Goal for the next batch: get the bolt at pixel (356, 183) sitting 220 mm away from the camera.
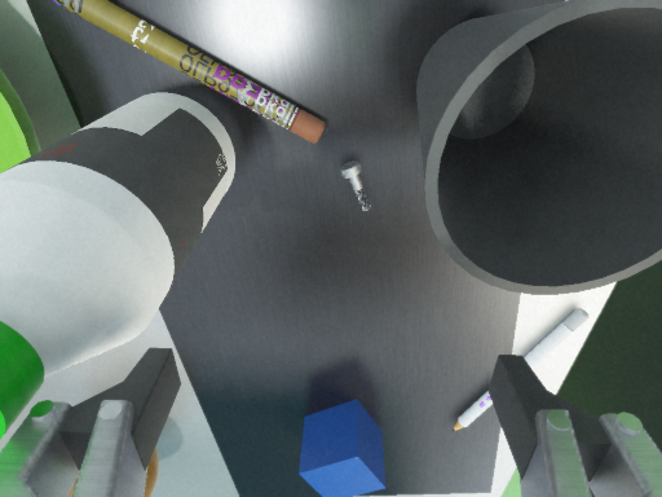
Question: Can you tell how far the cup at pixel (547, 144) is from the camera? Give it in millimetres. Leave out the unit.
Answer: 159

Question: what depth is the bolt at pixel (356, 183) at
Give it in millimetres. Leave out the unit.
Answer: 198

